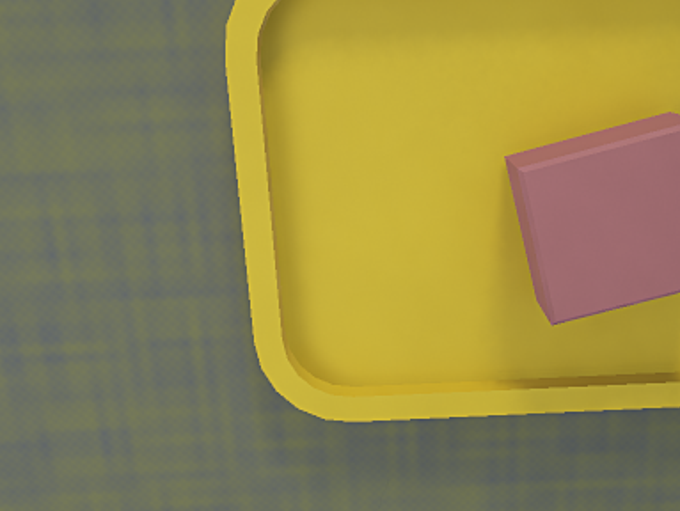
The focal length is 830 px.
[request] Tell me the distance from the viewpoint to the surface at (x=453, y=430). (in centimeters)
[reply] 23.8
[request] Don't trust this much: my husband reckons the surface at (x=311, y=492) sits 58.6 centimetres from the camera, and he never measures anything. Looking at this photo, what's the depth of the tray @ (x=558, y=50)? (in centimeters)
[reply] 20.8
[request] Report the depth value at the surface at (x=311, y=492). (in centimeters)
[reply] 24.5
